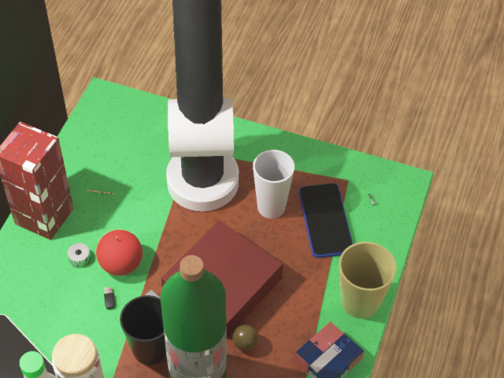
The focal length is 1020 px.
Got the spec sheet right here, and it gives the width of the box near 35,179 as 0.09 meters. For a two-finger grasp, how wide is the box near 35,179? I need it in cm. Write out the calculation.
Actual size ≈ 9.0 cm (your figure)
Answer: 9.0 cm
